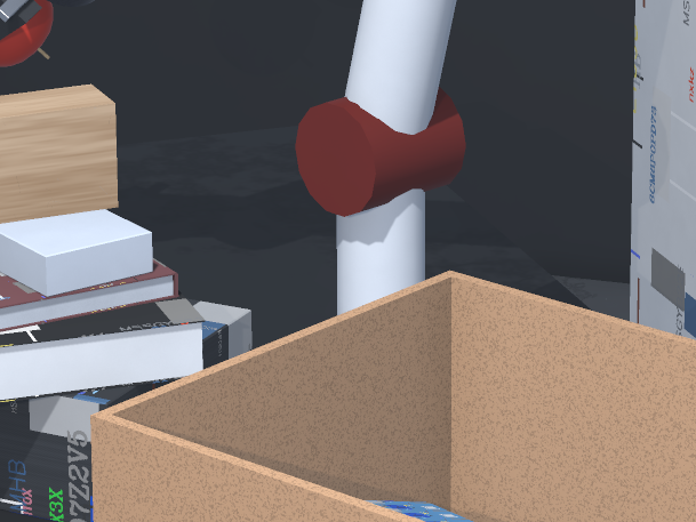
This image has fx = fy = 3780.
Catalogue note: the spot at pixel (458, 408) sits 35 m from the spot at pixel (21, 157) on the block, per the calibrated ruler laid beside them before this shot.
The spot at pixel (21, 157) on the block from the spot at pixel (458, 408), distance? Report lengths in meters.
Roughly 0.3 m. The 35 m figure must have the wrong number or unit.

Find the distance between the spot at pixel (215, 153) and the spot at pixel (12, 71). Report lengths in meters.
about 1.69 m

